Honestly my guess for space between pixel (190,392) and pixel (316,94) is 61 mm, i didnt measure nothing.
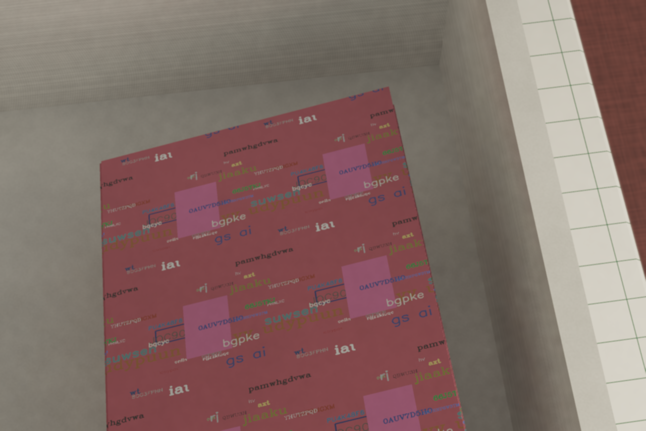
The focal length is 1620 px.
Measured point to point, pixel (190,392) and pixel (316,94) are 203 mm apart.
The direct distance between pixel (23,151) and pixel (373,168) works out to 177 mm.
